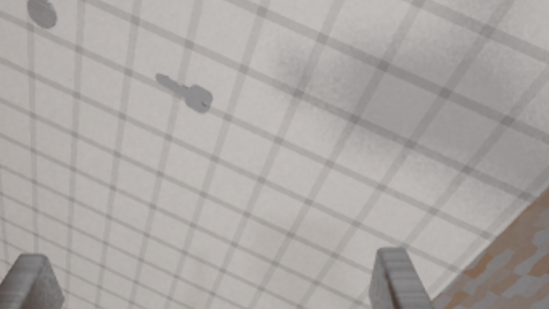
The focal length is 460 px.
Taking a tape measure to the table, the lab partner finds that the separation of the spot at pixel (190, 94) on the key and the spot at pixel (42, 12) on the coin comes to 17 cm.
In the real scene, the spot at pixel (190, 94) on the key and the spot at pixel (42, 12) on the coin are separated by 17 cm, point to point.
